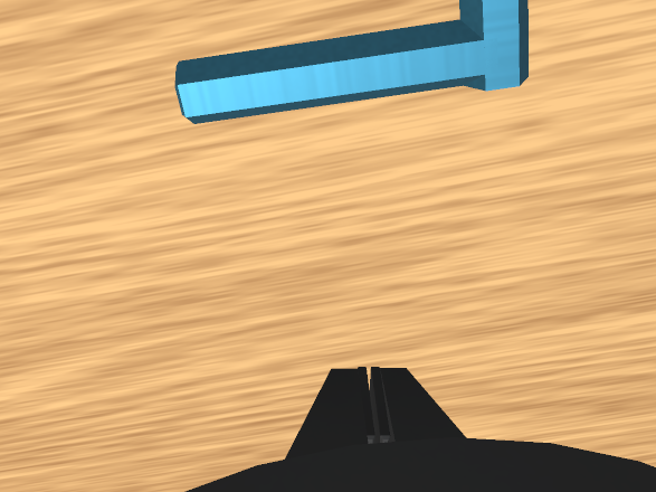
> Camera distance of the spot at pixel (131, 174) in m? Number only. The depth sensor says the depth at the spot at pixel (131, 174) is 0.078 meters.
0.078
